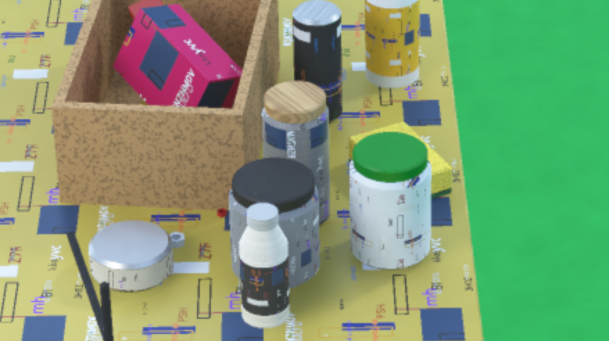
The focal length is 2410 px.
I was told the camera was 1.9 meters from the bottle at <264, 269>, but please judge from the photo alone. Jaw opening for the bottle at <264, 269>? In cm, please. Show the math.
Depth ≈ 233.5 cm
Edge pixels: (241, 266), (288, 264)
Apparent span = √((288 − 241)² + (266 − 264)²) = 47 px
True span = depth × apparent span ÷ focal length = 233.5 × 47 ÷ 2410 = 4.6 cm
